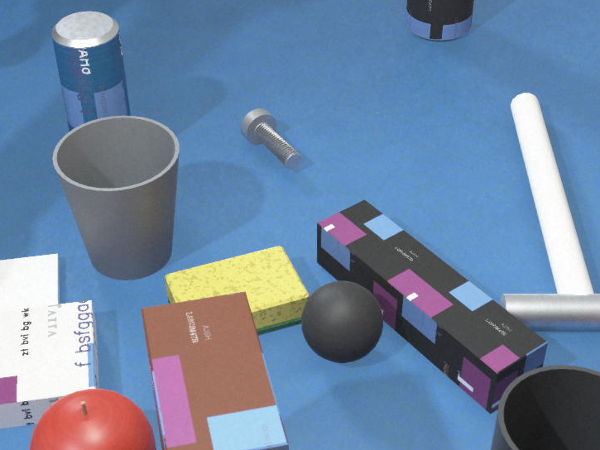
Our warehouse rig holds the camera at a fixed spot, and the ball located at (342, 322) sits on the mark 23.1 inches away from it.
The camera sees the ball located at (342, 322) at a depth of 23.1 inches.
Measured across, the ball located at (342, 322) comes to 1.8 inches.
